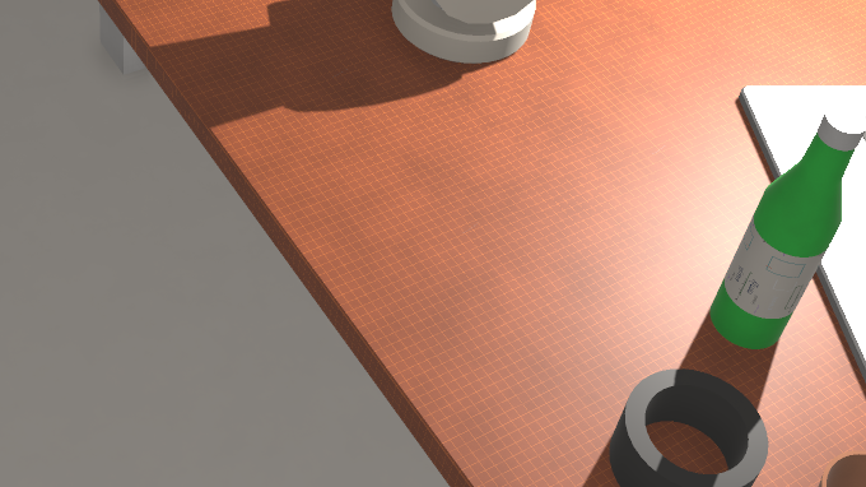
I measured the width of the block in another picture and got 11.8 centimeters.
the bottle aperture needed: 5.9 centimeters
